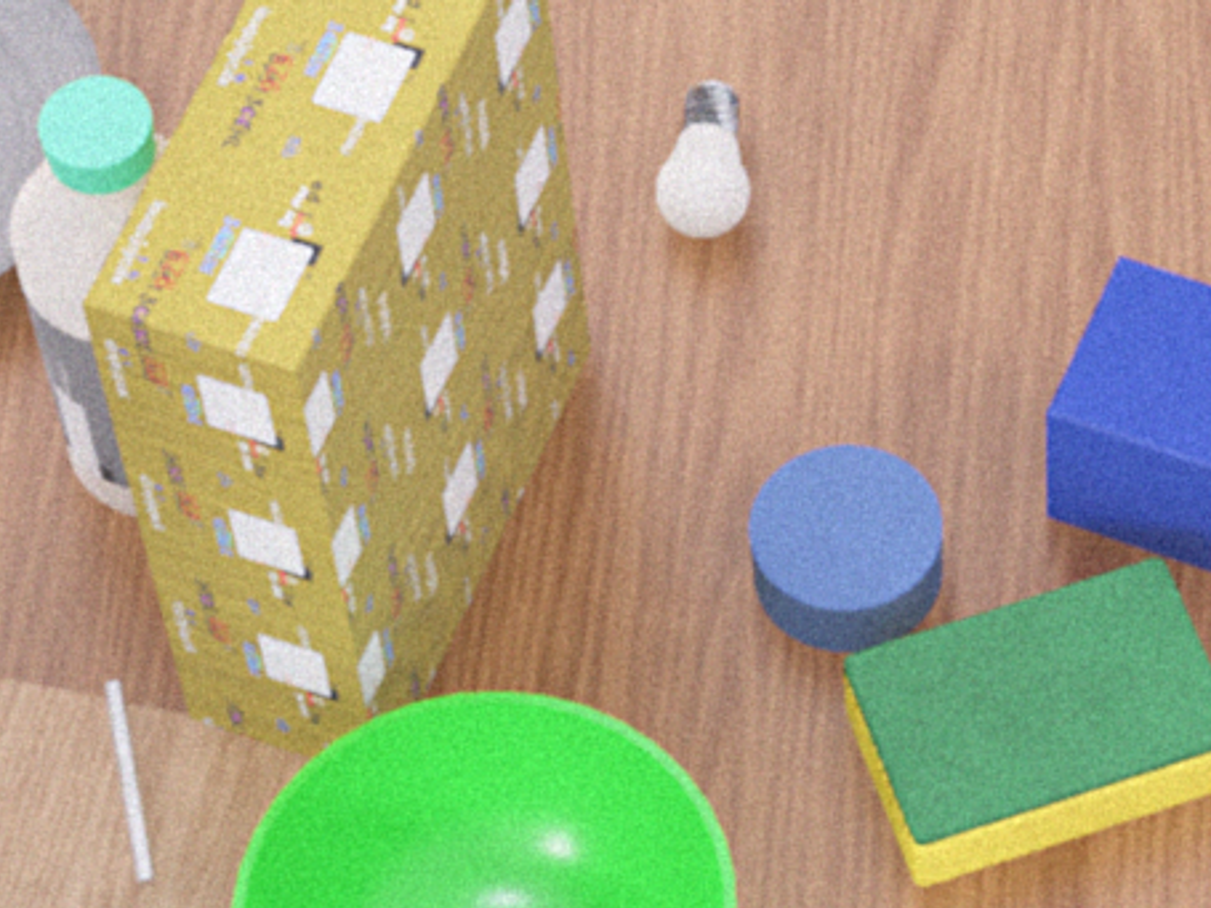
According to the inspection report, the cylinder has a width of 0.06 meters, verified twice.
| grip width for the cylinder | 0.06 meters. |
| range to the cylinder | 1.78 meters. |
